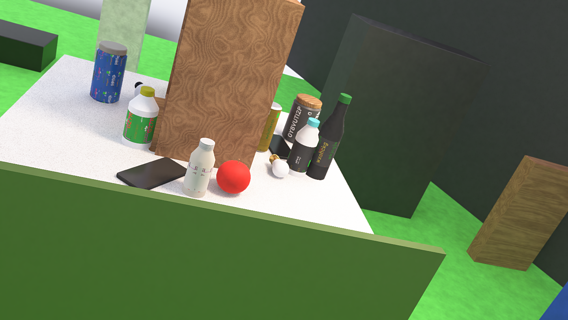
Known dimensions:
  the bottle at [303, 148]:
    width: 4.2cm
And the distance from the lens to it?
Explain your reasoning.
True span ≈ 4.2 cm, as given
Edges: (293, 143), (314, 151)
Apparent span = √((314 - 293)² + (151 - 143)²) = 22 px
Focal length ≈ 460 px
Distance from the camera = focal length · true span / apparent span = 460 · 4.2 / 22 = 87.8 cm
